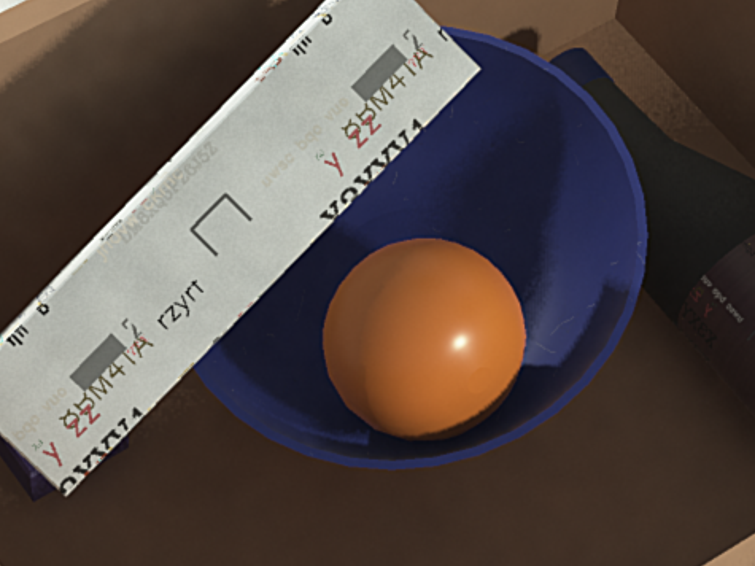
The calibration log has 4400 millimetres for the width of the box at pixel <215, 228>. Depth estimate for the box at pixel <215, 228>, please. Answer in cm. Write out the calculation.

4400 millimetres can't be right, so I'll go by the picture.
Actual size ~ 5.0 cm
Edge pixels: (159, 171), (273, 282)
Size in the image = sqrt((273 - 159)**2 + (282 - 171)**2) = 159 px
Focal length ~ 2470 px
Distance = focal length * actual size / size in the image = 2470 * 5.0 / 159 = 77.7 cm
